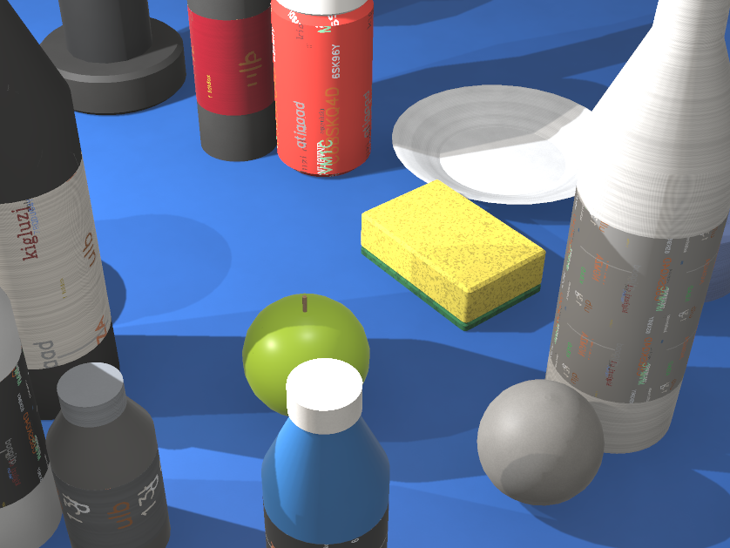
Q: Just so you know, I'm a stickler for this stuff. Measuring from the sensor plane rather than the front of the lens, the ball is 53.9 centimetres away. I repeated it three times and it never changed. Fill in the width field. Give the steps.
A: Depth ~ 53.9 cm (from the question)
Edges: (477, 442), (604, 442)
Apparent size = 604 - 477 = 127 px
Focal length ~ 1120 px
Physical size = depth * apparent size / focal length = 53.9 * 127 / 1120 = 6.1 cm
